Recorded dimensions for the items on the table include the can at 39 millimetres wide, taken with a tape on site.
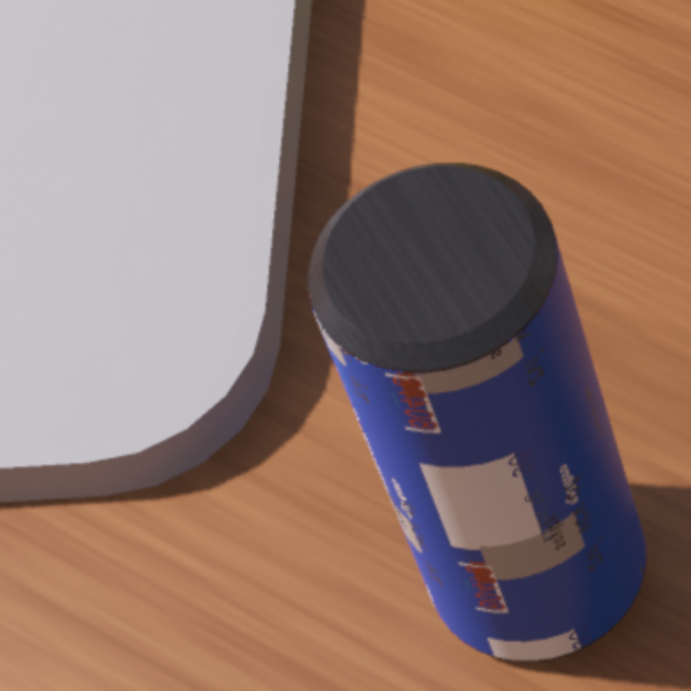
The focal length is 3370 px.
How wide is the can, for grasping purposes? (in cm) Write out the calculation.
Physical size = 3.9 cm, as given
So the width is 3.9 cm.
